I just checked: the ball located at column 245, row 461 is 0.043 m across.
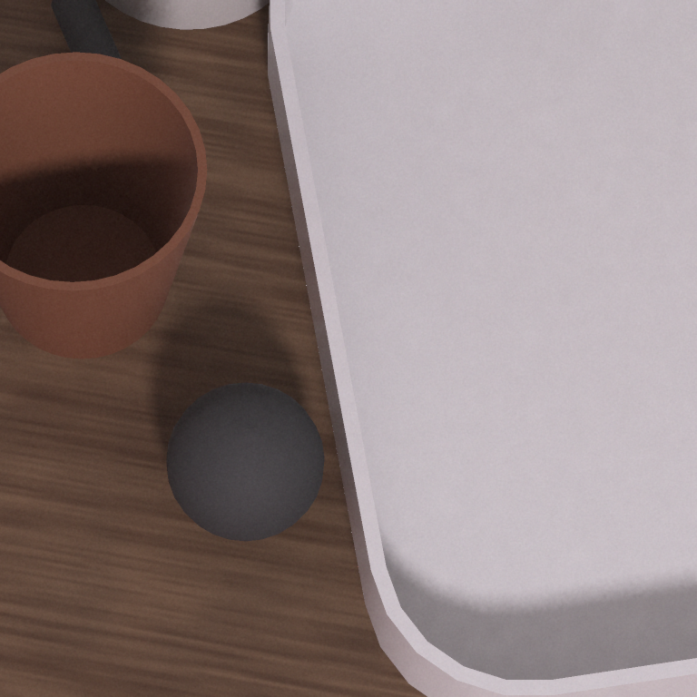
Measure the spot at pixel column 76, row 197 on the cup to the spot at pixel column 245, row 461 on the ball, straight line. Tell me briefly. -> I get 0.113 m.
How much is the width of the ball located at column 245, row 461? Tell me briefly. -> No need to estimate: it's 0.043 m.
